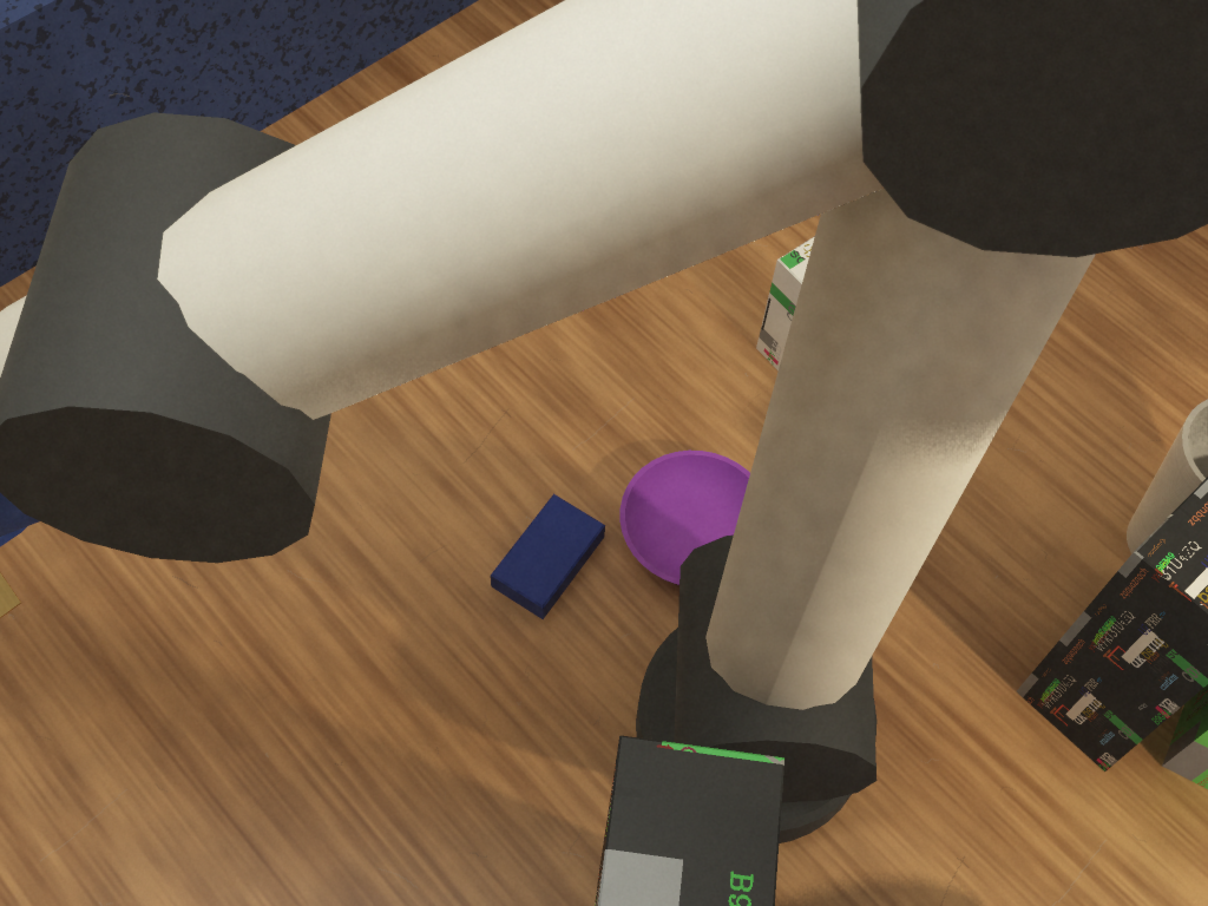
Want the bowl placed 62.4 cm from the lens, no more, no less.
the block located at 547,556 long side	6.3 cm
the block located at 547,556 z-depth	76.5 cm
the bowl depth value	79.8 cm
